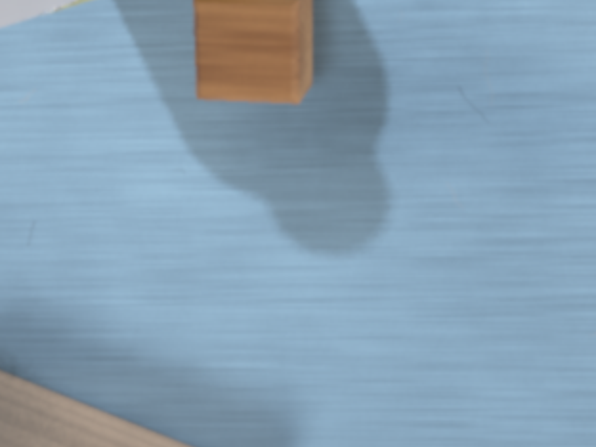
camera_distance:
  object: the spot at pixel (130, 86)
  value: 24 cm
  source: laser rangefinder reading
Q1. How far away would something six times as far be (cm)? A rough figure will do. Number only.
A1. 144

